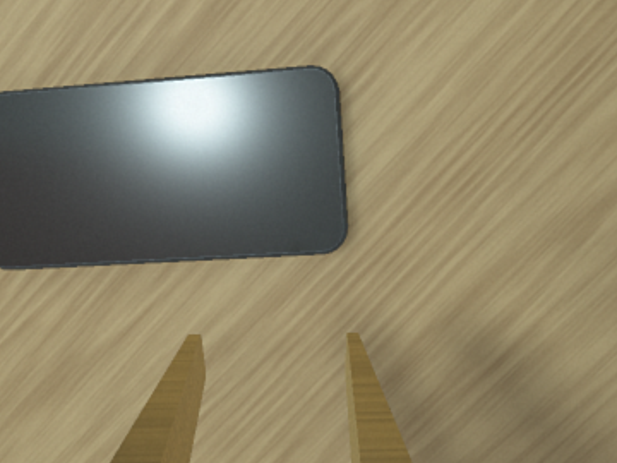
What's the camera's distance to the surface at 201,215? About 0.235 m.
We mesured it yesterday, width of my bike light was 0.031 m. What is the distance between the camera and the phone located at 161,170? About 0.235 m.
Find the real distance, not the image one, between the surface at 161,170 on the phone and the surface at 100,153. About 0.028 m.
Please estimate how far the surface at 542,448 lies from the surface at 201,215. About 0.173 m.
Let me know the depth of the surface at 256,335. About 0.247 m.
